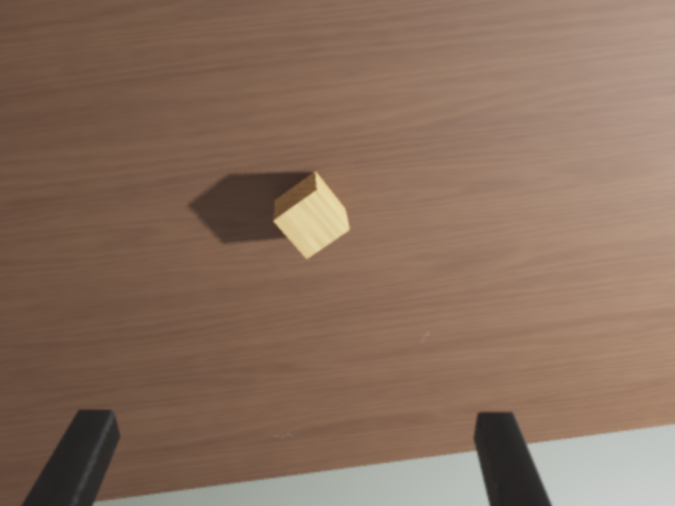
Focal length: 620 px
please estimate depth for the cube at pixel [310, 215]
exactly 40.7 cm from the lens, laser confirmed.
40.7 cm
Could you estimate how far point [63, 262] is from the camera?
44.9 cm
